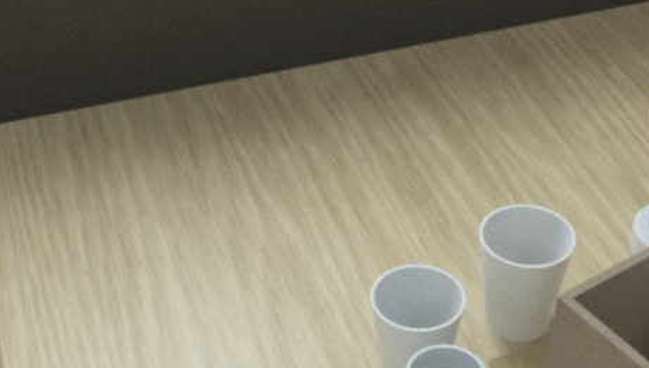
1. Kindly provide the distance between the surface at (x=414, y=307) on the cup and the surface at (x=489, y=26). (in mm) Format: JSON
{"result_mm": 593}
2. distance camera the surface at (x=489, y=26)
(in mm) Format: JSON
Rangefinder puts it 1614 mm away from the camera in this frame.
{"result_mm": 1614}
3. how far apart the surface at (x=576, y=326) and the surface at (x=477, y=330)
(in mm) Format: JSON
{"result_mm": 223}
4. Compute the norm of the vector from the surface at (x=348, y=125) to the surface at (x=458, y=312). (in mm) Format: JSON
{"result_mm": 435}
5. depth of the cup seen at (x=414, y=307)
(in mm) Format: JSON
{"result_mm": 1143}
